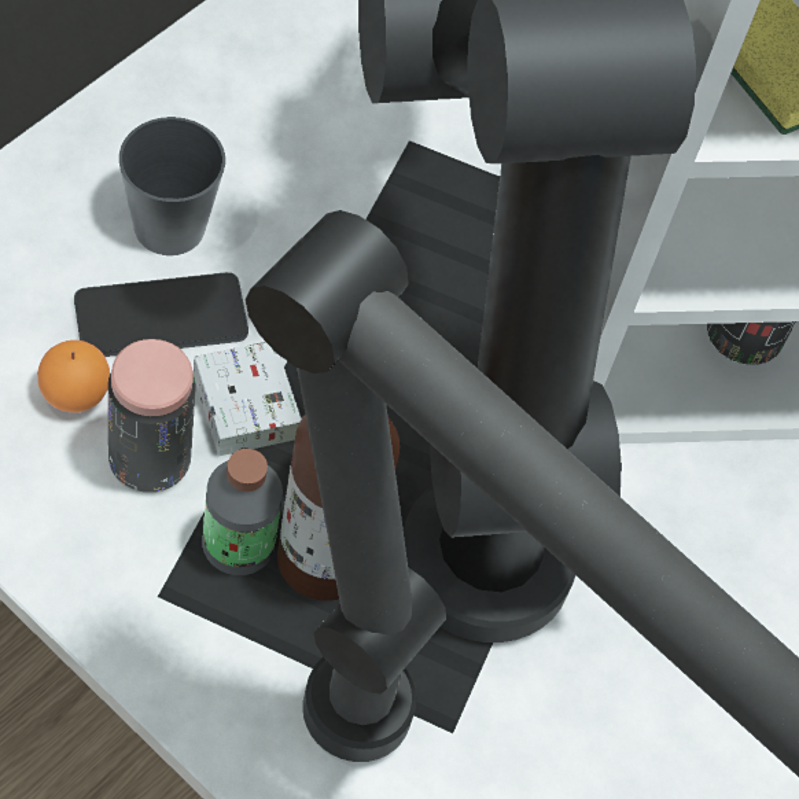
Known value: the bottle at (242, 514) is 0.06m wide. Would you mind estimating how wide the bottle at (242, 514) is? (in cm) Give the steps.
Physical size ≈ 6.0 cm (as stated)
There's nothing to calculate: the width is 6.0 cm.
